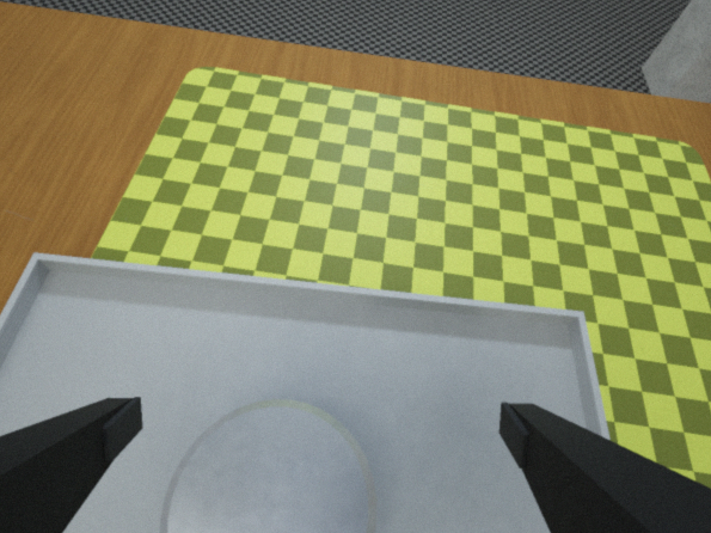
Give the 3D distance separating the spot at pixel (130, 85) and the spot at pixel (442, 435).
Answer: 0.336 m
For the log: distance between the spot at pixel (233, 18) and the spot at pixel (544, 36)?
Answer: 1.429 m
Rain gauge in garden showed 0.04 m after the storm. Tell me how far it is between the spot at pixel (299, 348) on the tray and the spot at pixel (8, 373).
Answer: 0.146 m
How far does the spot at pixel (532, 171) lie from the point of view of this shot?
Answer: 0.323 m
